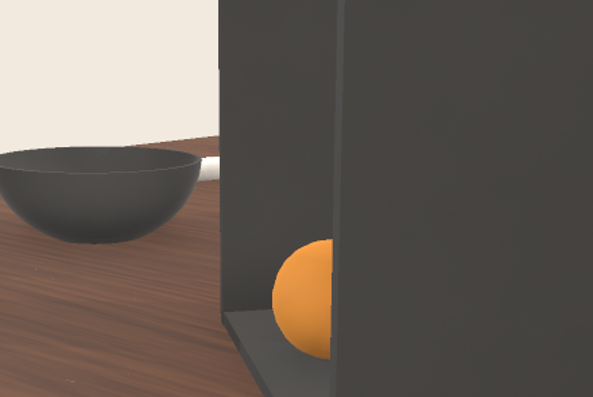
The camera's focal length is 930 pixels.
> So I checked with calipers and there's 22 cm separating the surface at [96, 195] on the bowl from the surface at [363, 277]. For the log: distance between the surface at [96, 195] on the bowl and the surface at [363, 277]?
22 cm
